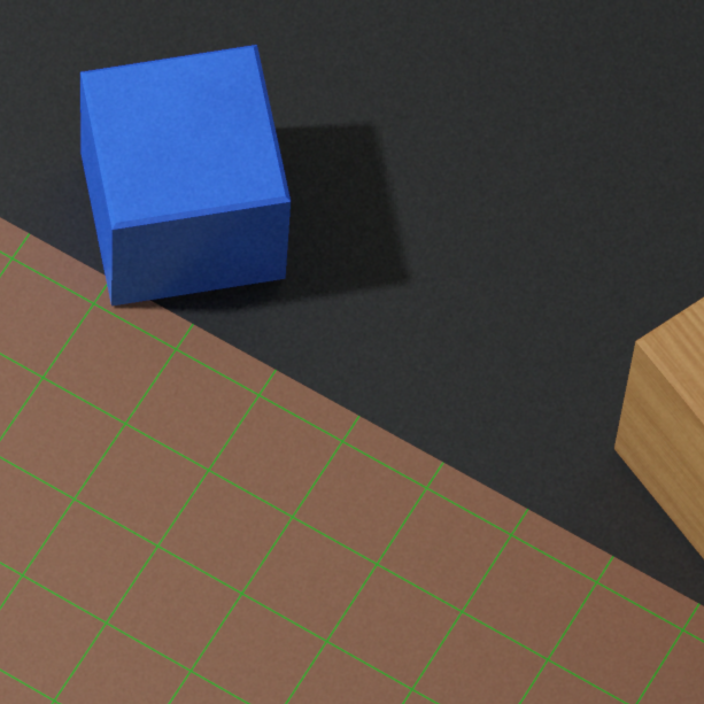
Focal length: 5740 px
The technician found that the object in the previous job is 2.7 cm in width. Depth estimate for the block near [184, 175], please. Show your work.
Actual span ~ 4.0 cm
Edges: (89, 190), (281, 159)
Span in the image = sqrt((281 - 89)**2 + (190 - 159)**2) = 194 px
Distance from the camera = focal length * actual span / span in the image = 5740 * 4.0 / 194 = 118.4 cm
